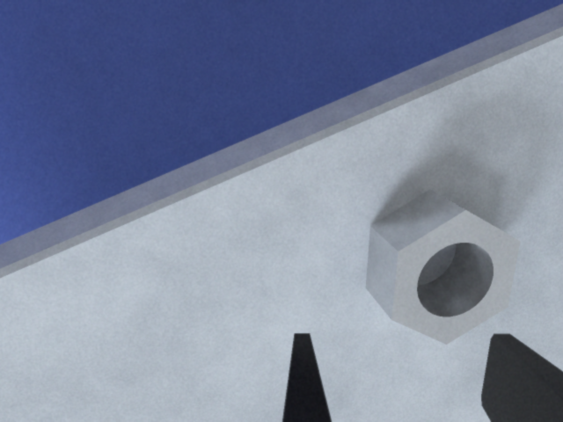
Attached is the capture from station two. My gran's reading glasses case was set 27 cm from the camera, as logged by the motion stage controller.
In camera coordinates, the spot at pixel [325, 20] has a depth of 78 cm.
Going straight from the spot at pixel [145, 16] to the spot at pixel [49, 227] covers 63 cm.
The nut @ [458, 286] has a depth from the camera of 17 cm.
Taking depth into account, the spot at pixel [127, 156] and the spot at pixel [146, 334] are 66 cm apart.
